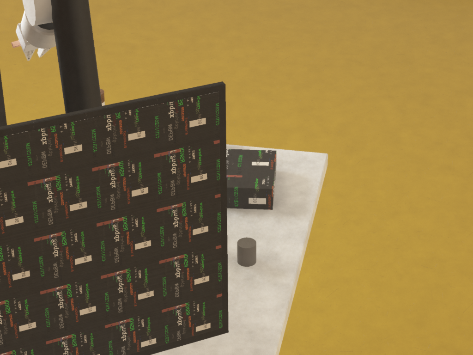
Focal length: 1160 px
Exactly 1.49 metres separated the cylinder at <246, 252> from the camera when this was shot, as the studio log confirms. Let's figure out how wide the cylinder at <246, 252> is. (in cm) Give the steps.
Depth = 149.0 cm, as given
Edge pixels: (237, 252), (256, 252)
Size in the image = 256 - 237 = 19 px
True size = depth × size in the image / focal length = 149.0 × 19 / 1160 = 2.4 cm
